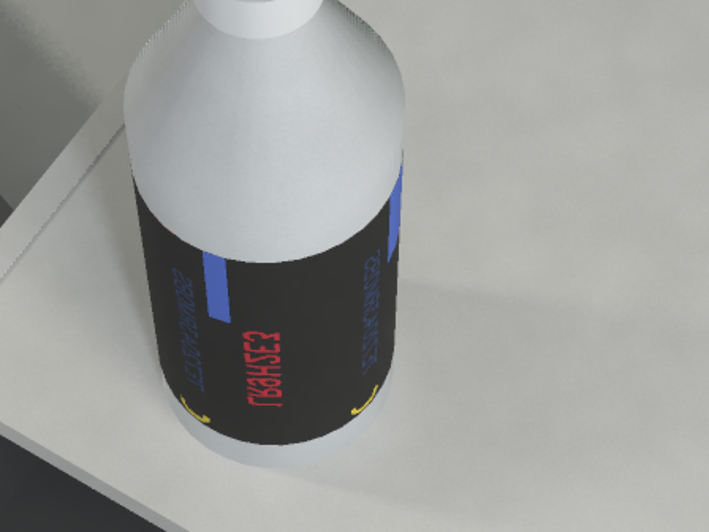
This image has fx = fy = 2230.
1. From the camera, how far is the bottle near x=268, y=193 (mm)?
about 510 mm
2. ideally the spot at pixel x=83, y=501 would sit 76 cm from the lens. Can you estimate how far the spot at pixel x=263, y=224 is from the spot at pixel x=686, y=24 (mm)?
about 240 mm
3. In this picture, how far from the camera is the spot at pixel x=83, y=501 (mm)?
about 708 mm
